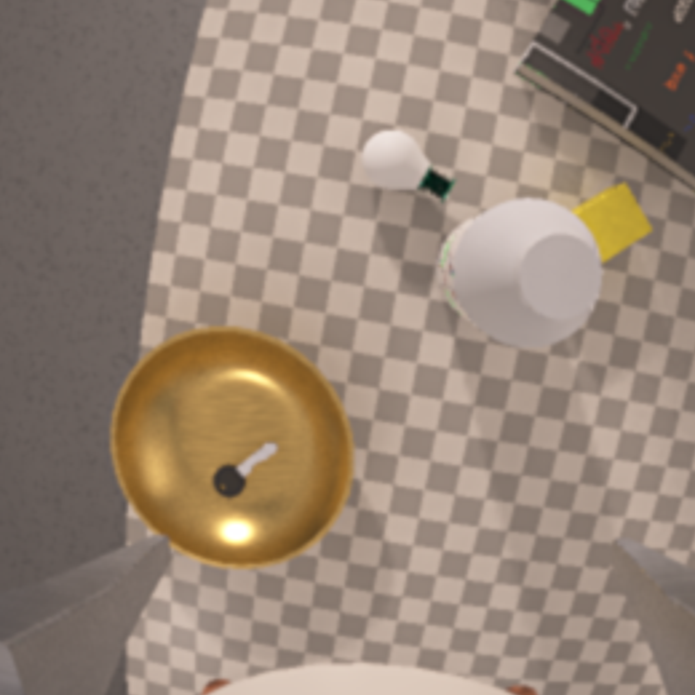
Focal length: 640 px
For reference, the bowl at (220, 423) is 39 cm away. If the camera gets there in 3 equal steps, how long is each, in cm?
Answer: 13 cm
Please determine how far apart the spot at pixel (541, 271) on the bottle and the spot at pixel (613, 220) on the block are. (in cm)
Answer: about 15.1 cm
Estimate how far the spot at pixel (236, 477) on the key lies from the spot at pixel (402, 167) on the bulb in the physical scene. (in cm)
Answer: about 21 cm
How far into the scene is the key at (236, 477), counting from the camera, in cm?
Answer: about 39 cm
